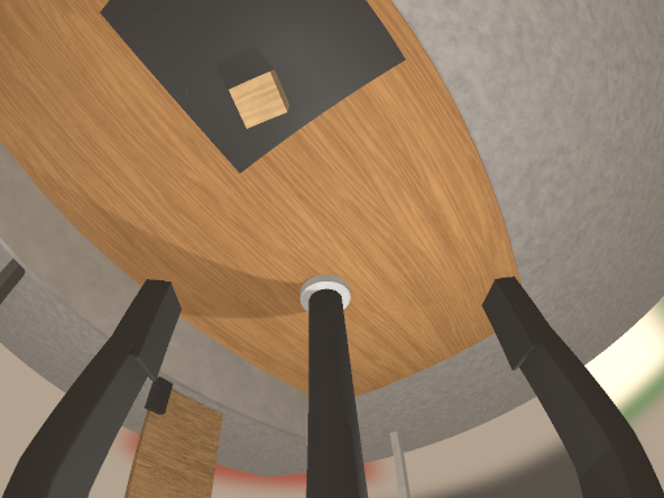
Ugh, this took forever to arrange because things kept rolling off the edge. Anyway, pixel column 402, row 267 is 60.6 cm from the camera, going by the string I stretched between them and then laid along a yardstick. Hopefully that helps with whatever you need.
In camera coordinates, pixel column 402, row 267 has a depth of 60.6 cm.
